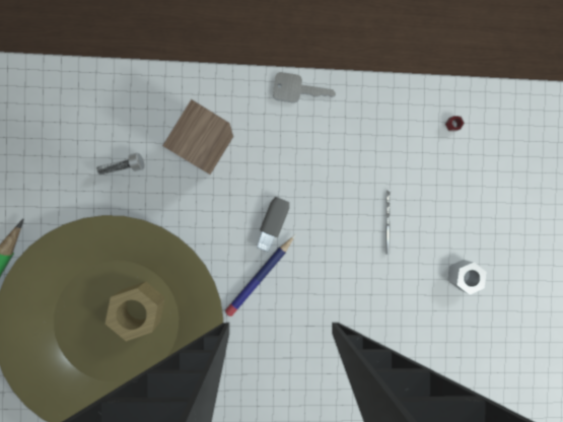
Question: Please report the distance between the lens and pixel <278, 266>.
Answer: 26.8 cm

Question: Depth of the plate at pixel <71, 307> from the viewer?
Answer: 24.7 cm

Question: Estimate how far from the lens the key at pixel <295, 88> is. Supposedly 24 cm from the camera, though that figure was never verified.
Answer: 26 cm

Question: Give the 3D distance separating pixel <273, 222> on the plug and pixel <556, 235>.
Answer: 27.8 cm

